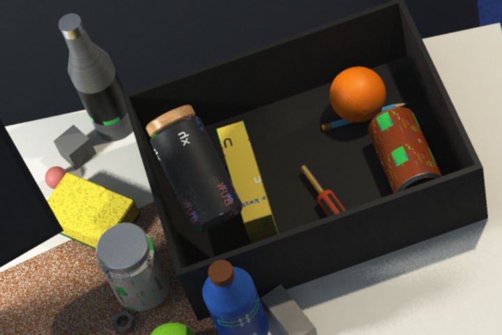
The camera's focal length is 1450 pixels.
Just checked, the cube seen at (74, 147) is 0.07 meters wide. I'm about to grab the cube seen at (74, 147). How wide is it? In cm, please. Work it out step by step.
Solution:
True span = 7.0 cm (as stated)
No estimate is needed, so the answer is 7.0 cm.
